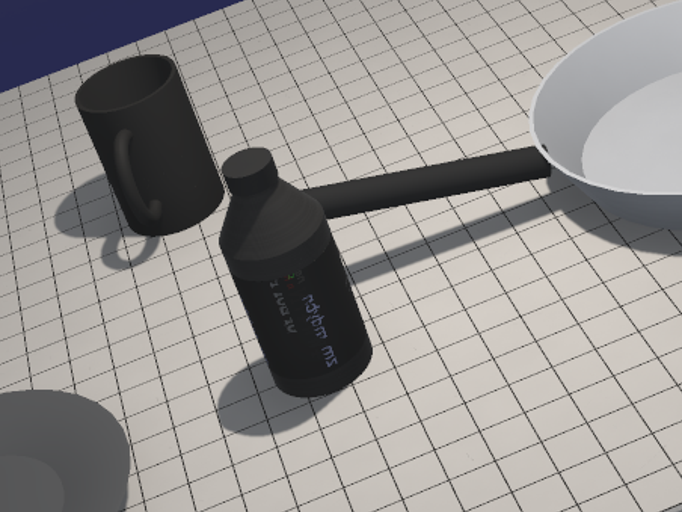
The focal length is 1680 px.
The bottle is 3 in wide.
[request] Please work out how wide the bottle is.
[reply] 3 in
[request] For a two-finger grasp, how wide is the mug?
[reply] 3.5 in
